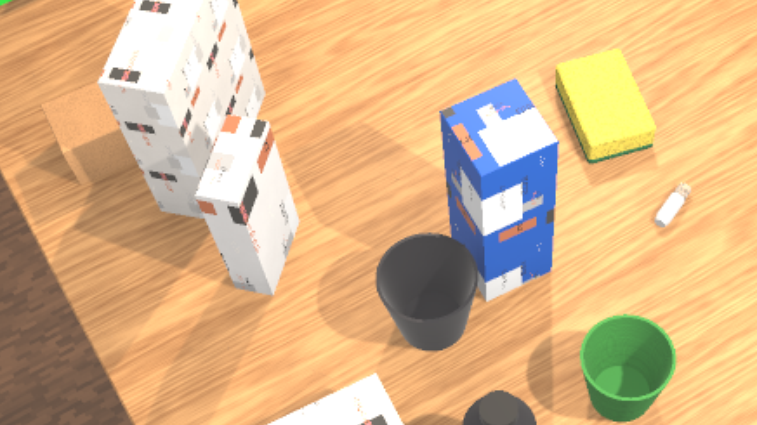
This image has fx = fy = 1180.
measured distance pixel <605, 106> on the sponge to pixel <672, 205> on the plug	12 cm.
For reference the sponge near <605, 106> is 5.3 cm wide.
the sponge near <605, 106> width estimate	5.3 cm.
